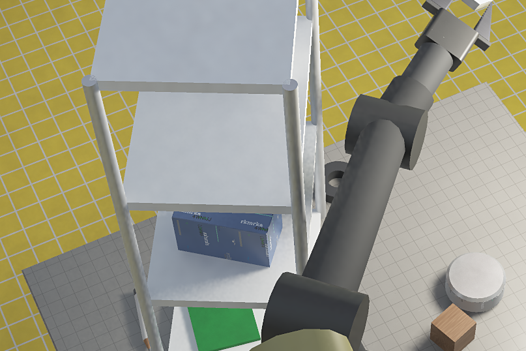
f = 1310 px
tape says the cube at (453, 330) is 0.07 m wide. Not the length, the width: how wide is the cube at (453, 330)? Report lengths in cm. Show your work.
True span = 7.0 cm (your figure)
No estimate is needed, so the answer is 7.0 cm.
